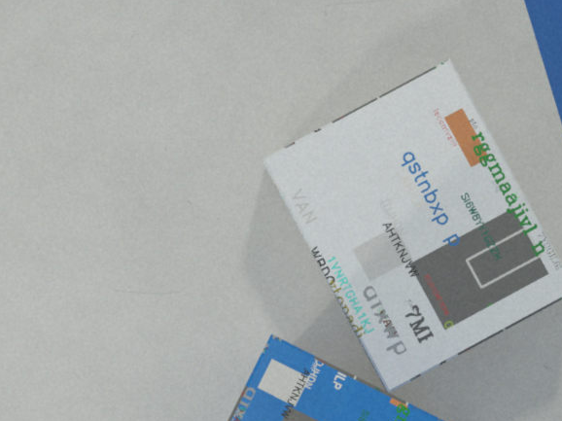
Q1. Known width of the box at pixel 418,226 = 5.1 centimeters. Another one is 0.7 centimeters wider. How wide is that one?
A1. 5.8 centimeters

